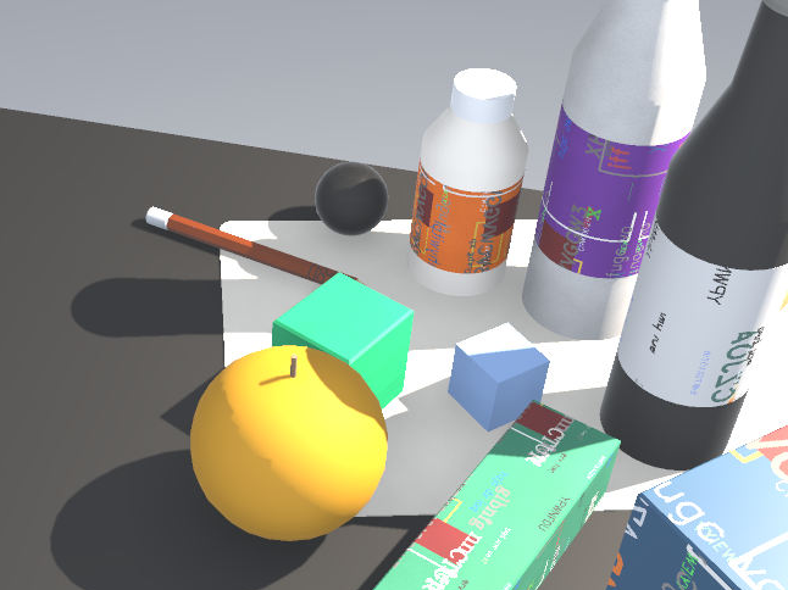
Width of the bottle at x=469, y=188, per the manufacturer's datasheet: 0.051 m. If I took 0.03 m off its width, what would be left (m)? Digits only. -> 0.021
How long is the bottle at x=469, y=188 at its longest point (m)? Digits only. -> 0.117
